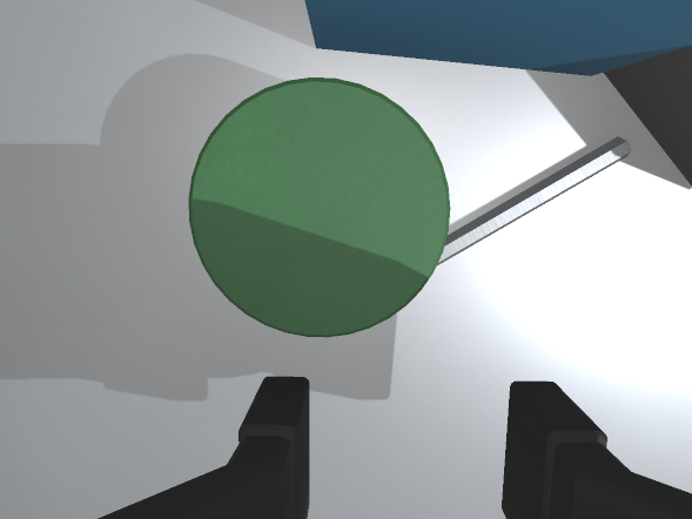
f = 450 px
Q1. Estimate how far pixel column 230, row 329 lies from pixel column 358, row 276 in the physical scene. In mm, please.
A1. 52 millimetres

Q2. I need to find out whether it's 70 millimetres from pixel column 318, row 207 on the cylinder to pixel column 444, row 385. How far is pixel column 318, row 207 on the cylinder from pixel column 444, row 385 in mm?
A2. 69 millimetres

